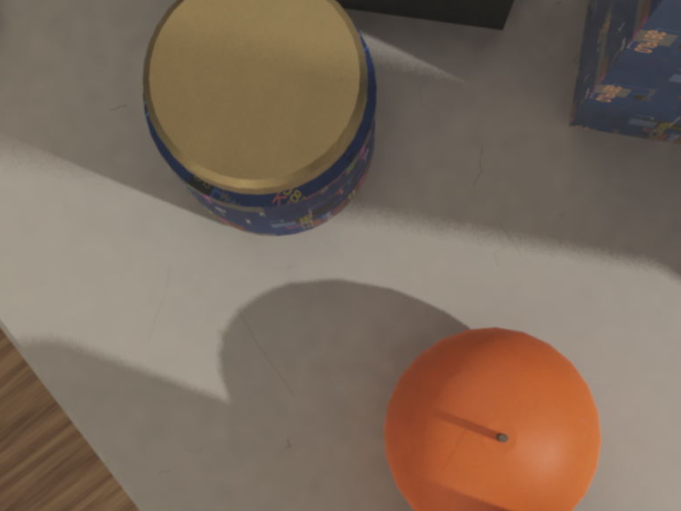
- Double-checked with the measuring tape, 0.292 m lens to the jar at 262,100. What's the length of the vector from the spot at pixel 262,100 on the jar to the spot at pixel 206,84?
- about 0.012 m
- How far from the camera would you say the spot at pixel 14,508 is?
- about 0.961 m
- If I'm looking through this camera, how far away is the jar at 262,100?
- 0.292 m
